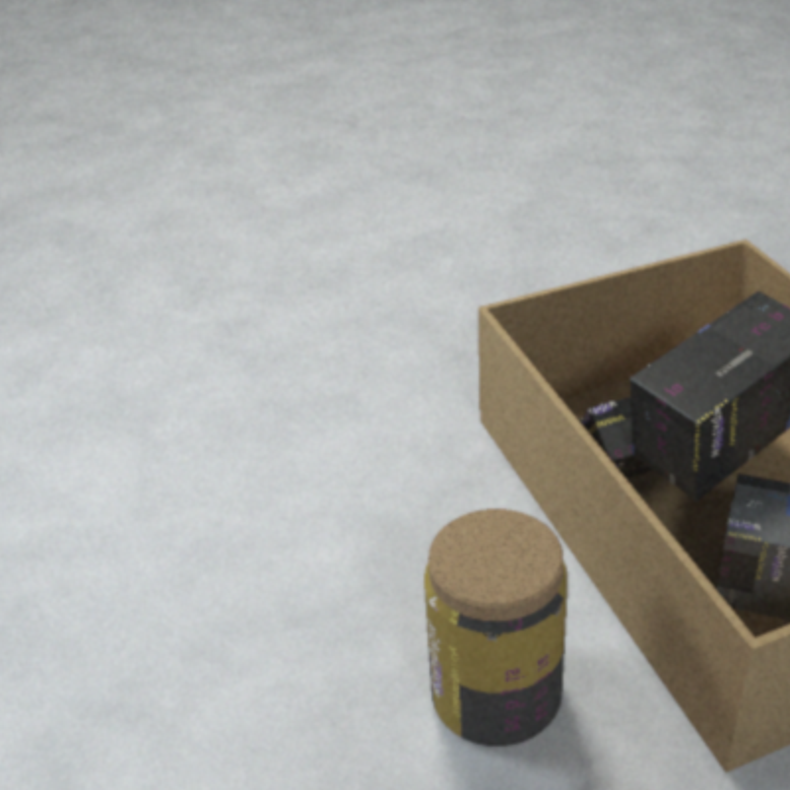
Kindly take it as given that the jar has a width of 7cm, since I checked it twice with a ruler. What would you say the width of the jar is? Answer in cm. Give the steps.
Actual size ≈ 7.0 cm (as stated)
There's nothing to calculate: the width is 7.0 cm.
